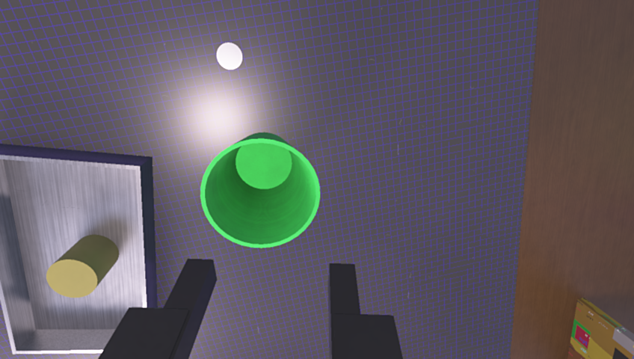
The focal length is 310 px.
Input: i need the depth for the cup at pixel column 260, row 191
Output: 325 millimetres
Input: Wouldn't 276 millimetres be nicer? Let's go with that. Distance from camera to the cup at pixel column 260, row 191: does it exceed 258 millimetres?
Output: yes
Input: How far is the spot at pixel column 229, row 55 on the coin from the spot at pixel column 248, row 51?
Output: 17 millimetres
